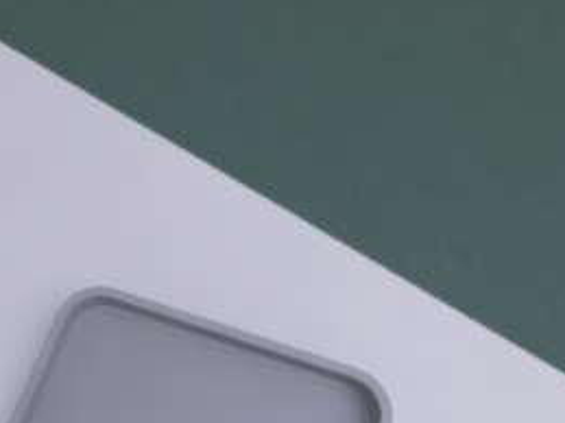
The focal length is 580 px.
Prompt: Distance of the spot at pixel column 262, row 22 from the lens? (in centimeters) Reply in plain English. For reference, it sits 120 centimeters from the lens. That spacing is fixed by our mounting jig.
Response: You said it's 120 centimetres.

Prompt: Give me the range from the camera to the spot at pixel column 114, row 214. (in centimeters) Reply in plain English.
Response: The depth is 27.4 centimetres.

